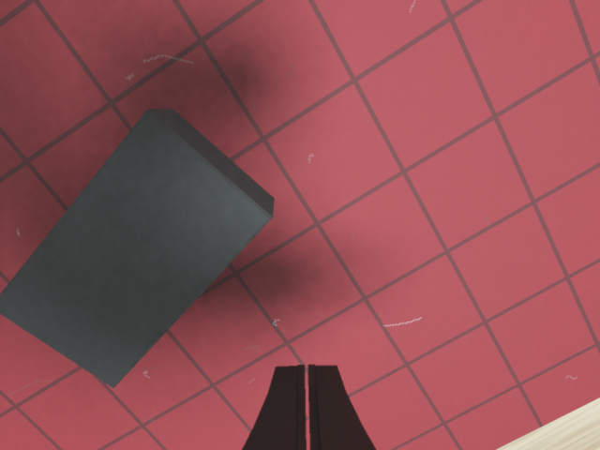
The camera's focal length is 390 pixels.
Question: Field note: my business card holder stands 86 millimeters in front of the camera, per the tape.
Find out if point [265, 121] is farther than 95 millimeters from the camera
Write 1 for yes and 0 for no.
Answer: 1

